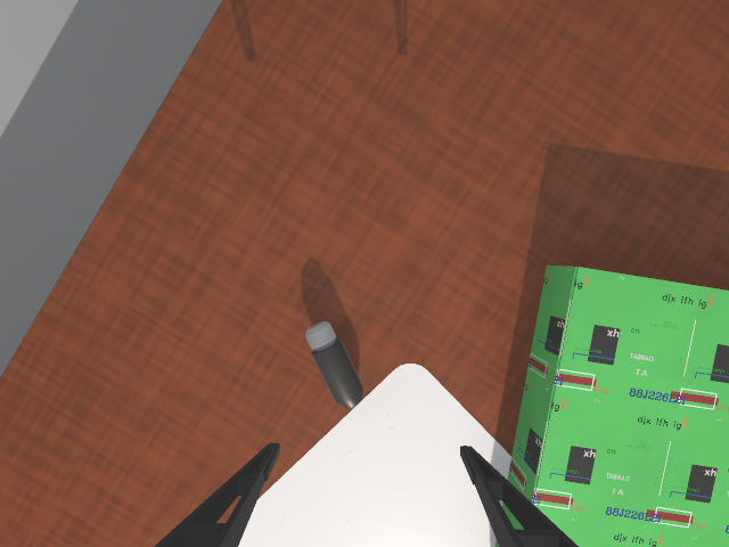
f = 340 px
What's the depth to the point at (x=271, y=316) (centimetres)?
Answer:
21.4 centimeters
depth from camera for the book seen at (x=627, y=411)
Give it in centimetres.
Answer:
18.6 centimeters
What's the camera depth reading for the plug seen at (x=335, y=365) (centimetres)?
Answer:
19.6 centimeters
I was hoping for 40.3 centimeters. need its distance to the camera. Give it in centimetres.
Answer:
19.6 centimeters
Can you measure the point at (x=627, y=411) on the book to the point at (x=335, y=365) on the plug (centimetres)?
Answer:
16.3 centimeters
